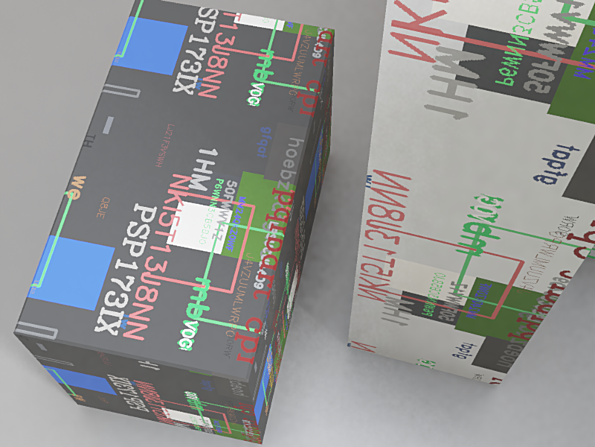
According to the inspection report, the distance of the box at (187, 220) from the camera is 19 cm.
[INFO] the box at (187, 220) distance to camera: 19 cm
